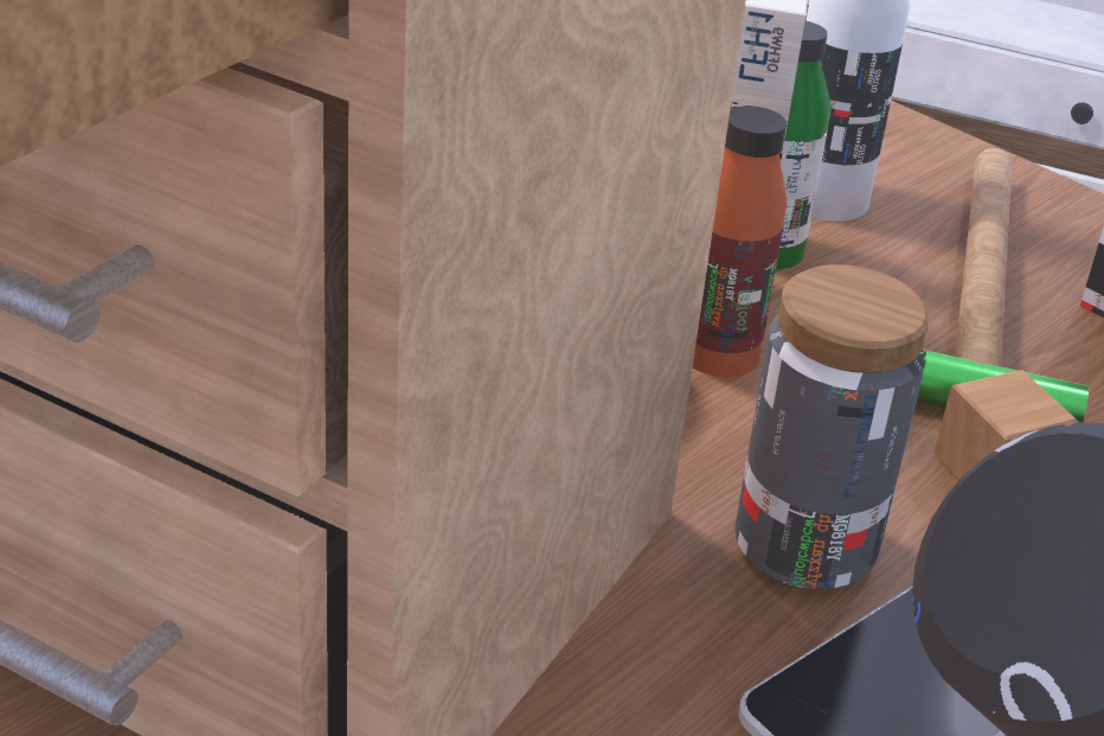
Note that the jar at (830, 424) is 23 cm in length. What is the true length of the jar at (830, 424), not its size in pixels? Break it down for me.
True span ≈ 23.0 cm (from the question)
So the length is 23.0 cm.
